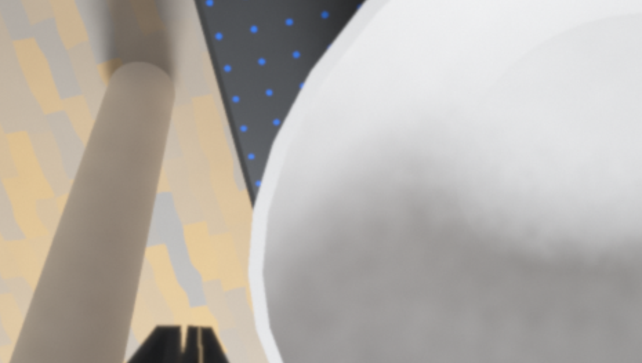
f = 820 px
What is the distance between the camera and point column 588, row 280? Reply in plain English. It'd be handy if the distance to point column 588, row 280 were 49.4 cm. About 24.2 cm from the camera.
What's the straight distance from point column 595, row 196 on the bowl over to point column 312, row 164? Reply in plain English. They're about 8.9 cm apart.
